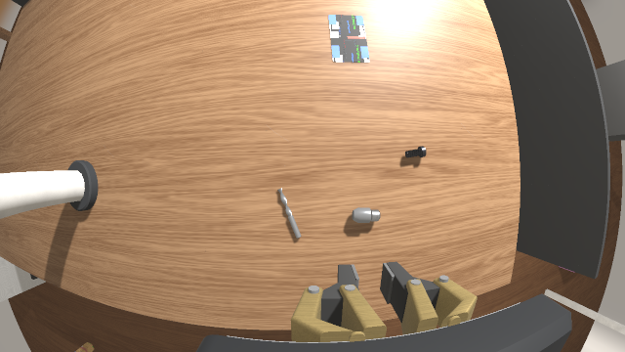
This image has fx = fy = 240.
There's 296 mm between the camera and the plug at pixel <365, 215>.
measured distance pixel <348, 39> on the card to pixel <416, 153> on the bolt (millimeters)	191
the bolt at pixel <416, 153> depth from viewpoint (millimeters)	305
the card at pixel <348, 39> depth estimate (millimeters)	311
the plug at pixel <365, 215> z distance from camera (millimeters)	296
